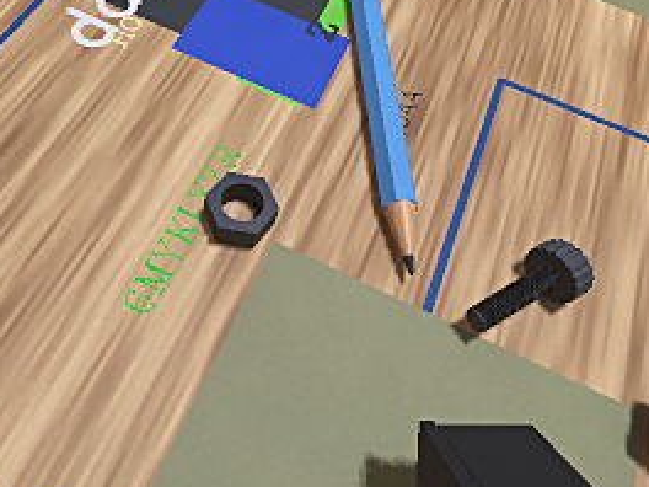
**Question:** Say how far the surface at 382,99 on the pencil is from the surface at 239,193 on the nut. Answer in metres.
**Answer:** 0.039 m.

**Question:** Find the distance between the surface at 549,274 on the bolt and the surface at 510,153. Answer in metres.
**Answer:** 0.035 m.

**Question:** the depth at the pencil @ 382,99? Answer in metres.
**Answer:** 0.14 m.

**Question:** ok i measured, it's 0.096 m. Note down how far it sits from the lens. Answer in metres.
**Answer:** 0.096 m.

